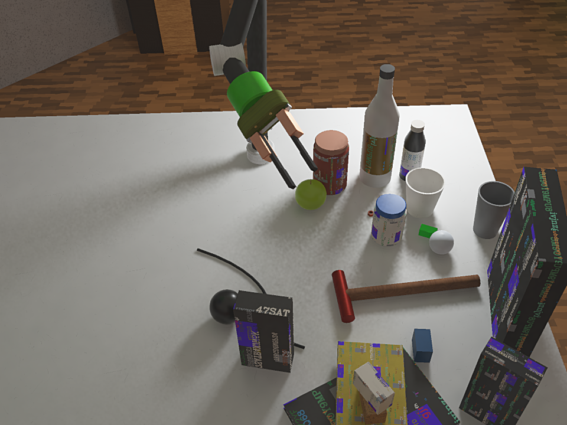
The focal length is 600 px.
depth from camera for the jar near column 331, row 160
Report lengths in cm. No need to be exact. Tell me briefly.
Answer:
Somewhere near 132 centimeters.
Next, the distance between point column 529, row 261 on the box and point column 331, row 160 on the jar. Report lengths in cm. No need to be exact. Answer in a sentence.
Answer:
I'd say 51 centimeters.
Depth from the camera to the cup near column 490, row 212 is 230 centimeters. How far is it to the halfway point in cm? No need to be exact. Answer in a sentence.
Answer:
That comes to 115 centimeters.
